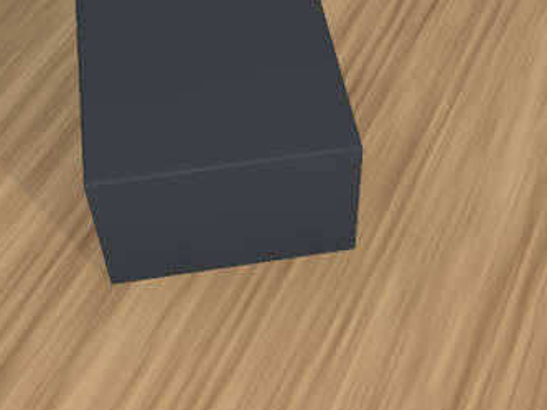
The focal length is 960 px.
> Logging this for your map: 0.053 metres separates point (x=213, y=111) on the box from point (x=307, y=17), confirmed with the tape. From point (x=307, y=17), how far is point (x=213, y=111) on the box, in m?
0.053 metres
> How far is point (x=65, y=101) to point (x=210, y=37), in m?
0.089 metres
